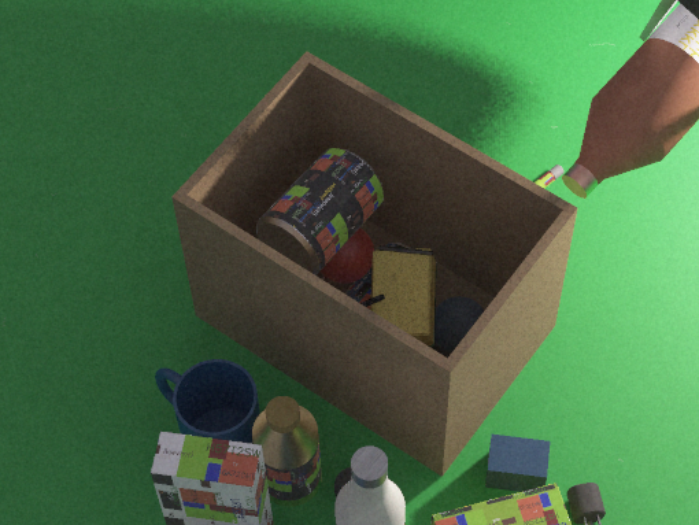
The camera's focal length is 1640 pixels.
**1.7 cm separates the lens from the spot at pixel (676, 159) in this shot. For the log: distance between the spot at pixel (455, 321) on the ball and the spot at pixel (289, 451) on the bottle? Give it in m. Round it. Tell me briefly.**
Approximately 0.2 m.

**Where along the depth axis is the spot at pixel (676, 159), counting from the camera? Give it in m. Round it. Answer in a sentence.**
Roughly 1.7 m. The 1.7 cm figure must have the wrong number or unit.

